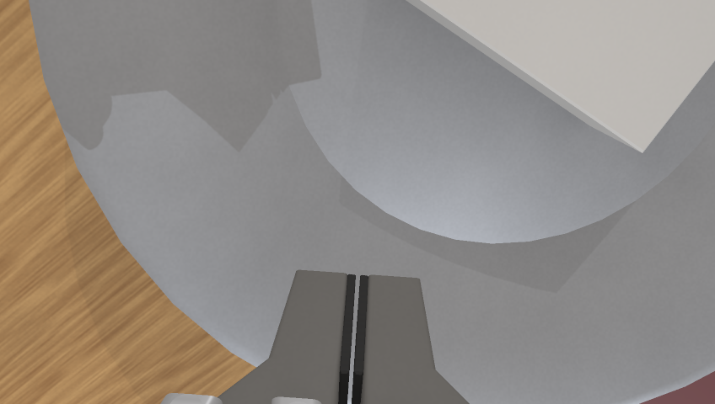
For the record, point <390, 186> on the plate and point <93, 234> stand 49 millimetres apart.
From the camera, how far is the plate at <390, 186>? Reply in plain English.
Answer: The plate at <390, 186> has a depth from the camera of 99 millimetres.
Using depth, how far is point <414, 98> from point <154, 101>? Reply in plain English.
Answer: The Euclidean distance from point <414, 98> to point <154, 101> measures 38 millimetres.
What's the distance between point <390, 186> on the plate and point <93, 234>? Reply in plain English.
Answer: Between point <390, 186> on the plate and point <93, 234>, the distance is 49 millimetres.
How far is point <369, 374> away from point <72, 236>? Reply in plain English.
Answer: The 3D distance between point <369, 374> and point <72, 236> comes to 60 millimetres.
